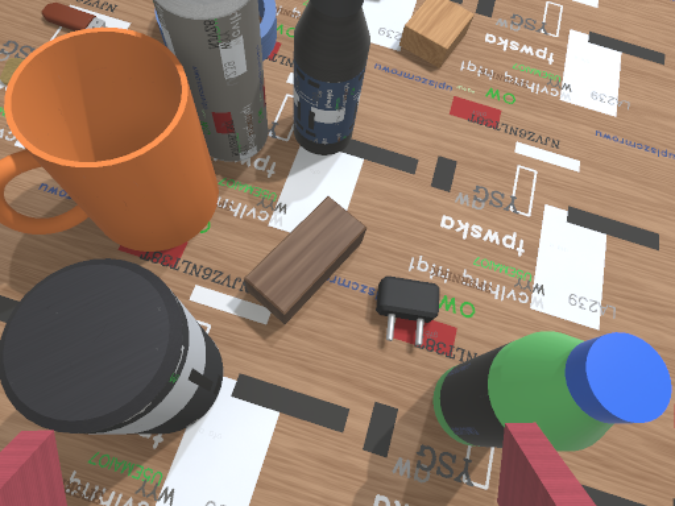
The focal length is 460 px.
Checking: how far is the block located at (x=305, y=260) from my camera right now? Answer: 28.8 centimeters.
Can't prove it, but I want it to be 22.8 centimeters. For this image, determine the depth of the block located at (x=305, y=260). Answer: 28.8 centimeters.
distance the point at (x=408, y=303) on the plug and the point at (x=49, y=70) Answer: 24.2 centimeters.
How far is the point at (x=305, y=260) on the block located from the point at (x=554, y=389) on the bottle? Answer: 16 centimeters.
